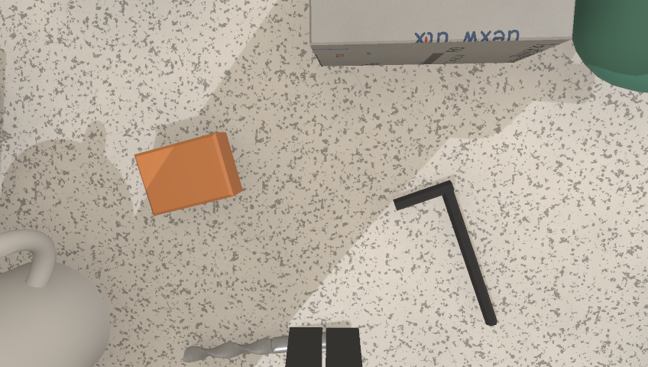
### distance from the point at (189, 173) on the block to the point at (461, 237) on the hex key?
Looks like 14 centimetres.

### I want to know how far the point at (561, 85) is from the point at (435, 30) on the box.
Straight line: 9 centimetres.

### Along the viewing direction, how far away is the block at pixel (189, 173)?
18.8 centimetres.

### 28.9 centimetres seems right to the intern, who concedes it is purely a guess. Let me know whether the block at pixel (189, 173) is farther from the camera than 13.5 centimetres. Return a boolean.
True

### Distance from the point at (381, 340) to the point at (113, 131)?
The distance is about 18.6 centimetres.

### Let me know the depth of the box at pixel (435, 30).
I'd say 13.8 centimetres.

